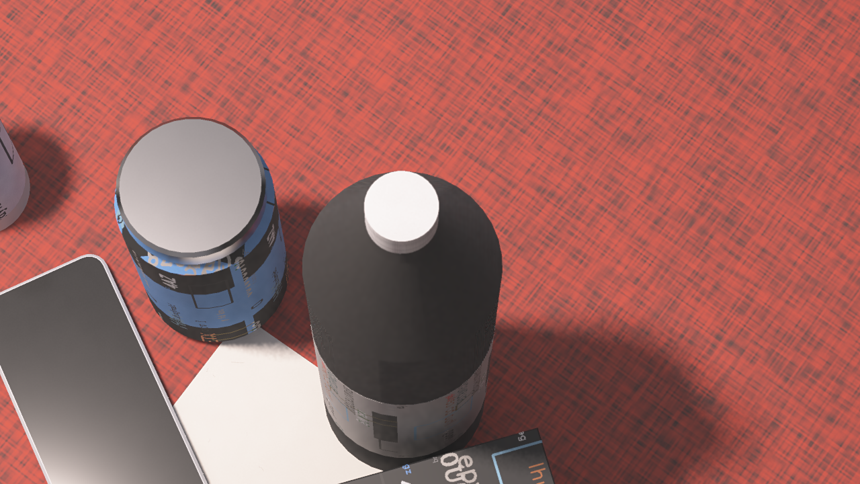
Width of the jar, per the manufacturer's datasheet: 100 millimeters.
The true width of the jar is 100 millimeters.
